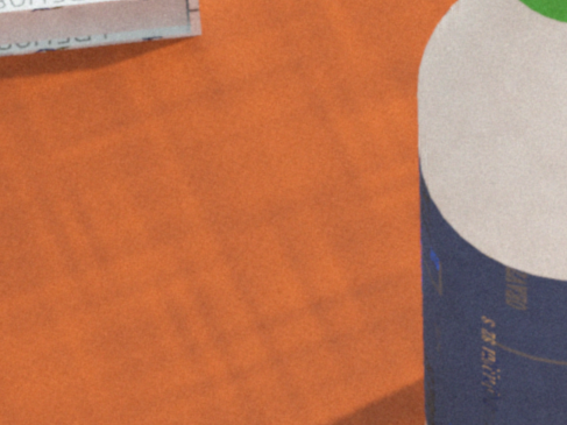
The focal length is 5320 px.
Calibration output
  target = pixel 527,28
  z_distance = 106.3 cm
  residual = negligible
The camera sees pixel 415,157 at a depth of 126.7 cm.
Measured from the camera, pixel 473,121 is 108.2 cm away.
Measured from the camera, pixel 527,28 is 106.3 cm away.
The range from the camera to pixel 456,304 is 113 cm.
